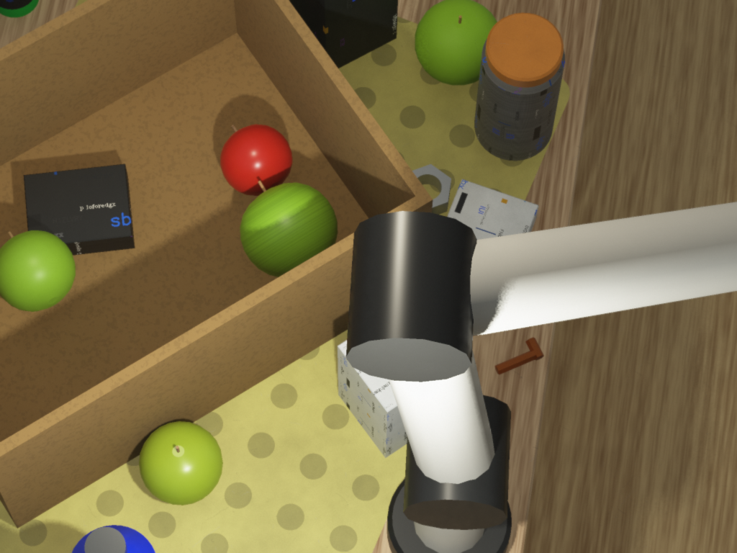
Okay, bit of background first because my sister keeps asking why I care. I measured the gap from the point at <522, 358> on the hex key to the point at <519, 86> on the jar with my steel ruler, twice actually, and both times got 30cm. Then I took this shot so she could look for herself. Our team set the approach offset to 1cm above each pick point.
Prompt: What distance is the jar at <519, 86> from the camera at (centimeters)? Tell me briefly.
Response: 248cm from the camera.

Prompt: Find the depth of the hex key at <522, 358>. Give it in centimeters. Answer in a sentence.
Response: It's 254cm away.

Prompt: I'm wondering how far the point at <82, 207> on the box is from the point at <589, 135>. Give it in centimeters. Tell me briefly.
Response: 150cm

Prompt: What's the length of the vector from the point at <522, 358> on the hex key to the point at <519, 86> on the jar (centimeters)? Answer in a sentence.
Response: The answer is 30cm.

